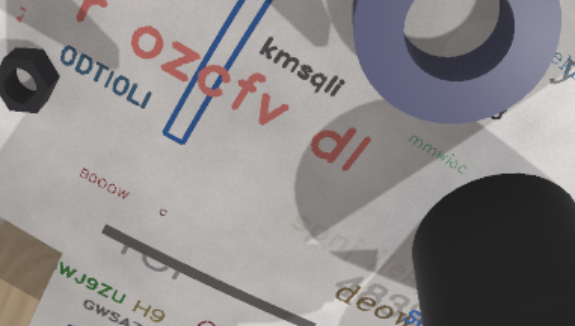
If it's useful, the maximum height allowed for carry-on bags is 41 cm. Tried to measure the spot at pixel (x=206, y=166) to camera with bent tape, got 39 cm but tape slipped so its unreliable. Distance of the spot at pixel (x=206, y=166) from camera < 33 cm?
yes
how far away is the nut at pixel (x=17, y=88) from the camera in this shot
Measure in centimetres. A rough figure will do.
20 cm
